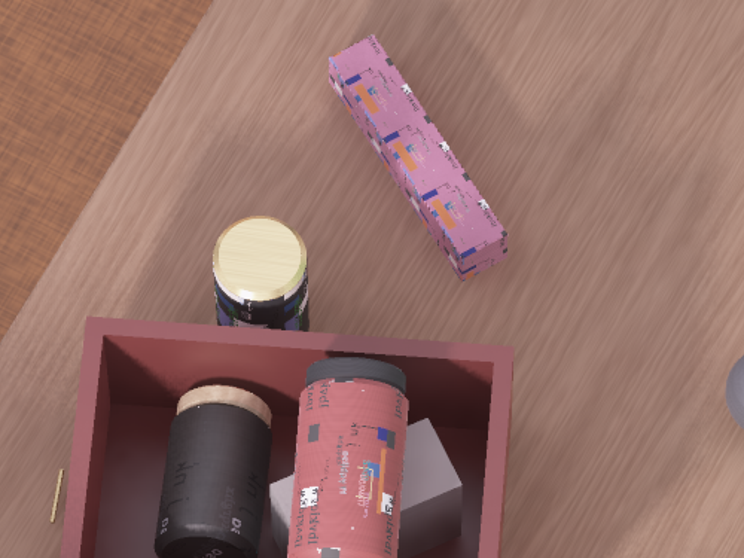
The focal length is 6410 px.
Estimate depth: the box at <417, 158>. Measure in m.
4.62
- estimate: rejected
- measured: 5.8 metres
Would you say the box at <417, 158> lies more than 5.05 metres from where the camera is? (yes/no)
Yes.
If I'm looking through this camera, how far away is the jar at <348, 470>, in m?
5.51
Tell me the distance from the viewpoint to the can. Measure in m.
5.64
